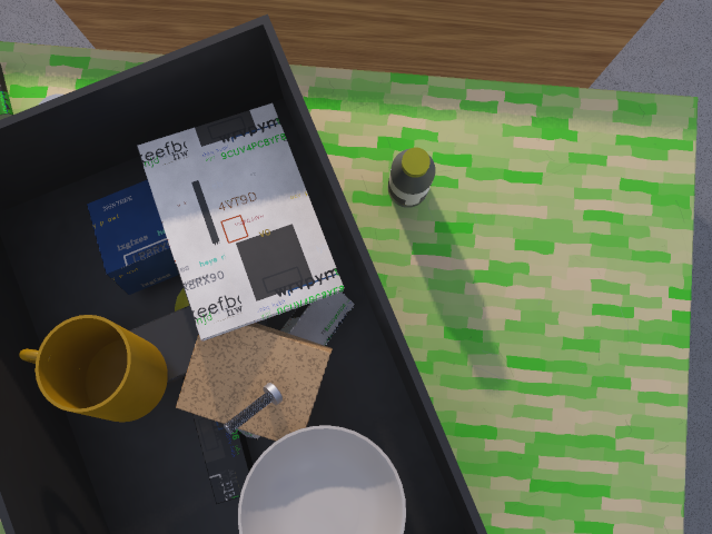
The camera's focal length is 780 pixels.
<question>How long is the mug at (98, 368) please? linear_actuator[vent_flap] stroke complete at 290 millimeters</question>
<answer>about 128 millimeters</answer>
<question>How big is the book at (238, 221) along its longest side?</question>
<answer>about 220 millimeters</answer>
